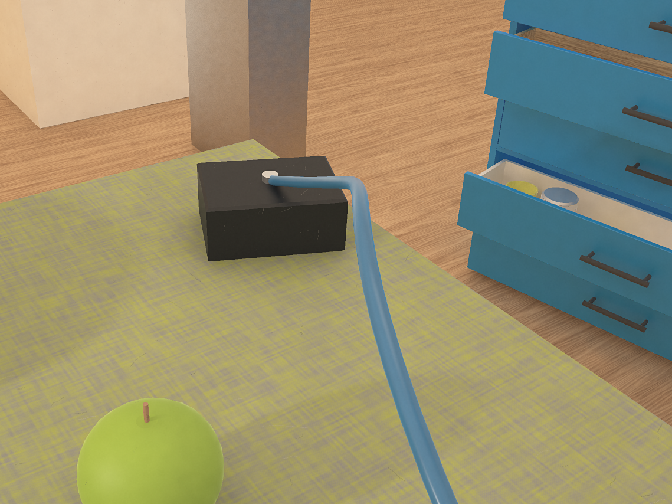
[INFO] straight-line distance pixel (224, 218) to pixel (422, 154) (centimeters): 190.4
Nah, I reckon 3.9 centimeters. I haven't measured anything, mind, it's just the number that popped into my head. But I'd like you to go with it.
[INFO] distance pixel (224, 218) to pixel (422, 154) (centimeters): 190.4
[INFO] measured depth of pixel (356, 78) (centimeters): 295
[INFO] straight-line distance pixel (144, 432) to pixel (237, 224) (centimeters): 24.3
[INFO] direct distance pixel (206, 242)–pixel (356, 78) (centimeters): 241.7
